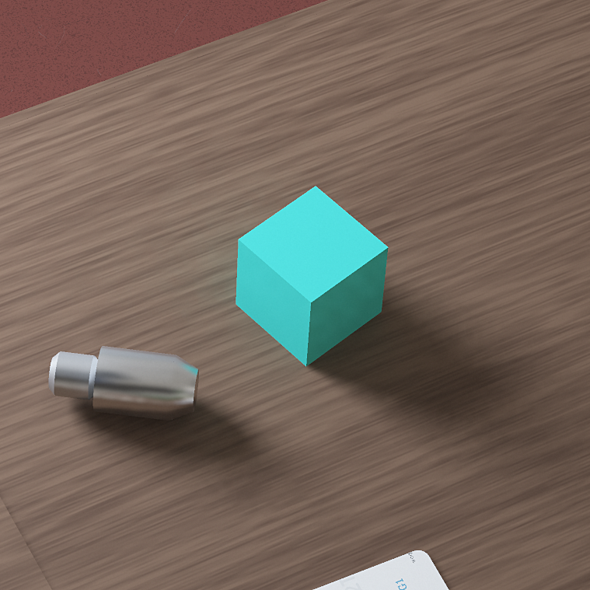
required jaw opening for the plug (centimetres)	1.9
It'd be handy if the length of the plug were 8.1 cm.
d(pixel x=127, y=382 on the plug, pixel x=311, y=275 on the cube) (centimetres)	6.2
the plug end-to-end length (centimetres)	4.3
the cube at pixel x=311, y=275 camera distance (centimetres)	84.2
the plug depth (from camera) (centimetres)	83.2
